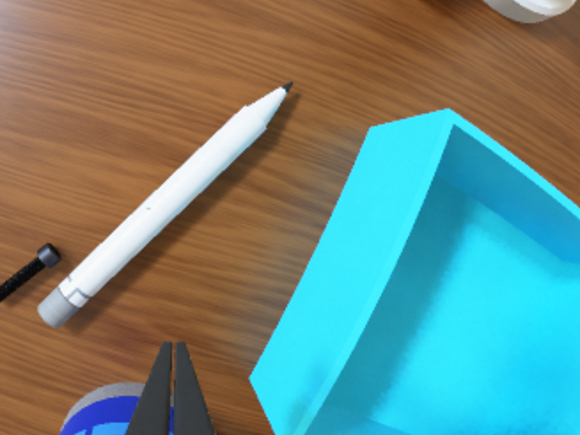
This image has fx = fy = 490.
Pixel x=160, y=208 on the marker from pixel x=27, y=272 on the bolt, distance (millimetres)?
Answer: 61 mm.
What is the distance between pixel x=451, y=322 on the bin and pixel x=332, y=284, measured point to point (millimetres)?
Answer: 87 mm.
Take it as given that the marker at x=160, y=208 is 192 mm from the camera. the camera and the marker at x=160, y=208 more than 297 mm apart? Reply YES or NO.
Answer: NO.
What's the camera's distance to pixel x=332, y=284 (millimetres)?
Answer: 190 mm.
